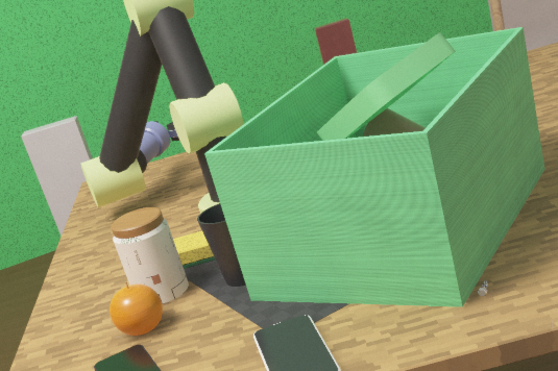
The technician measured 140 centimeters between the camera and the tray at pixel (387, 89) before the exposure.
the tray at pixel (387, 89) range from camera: 140 centimeters.
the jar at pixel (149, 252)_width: 10.2 centimeters.
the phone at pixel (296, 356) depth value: 128 centimeters.
